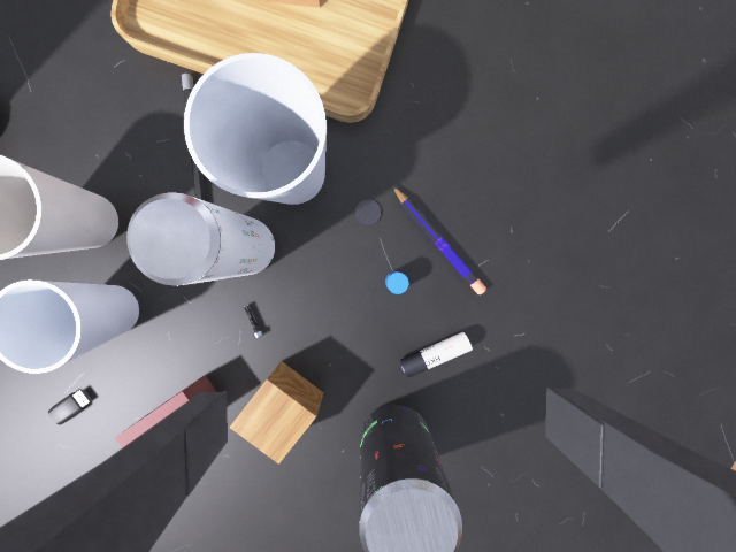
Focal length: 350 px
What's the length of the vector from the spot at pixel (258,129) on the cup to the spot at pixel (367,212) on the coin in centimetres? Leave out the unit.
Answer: 11.5
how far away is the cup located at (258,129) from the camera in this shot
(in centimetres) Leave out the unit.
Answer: 28.7
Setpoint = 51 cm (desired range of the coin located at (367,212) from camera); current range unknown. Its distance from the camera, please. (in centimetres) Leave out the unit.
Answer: 32.9
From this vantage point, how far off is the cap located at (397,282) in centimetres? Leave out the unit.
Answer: 31
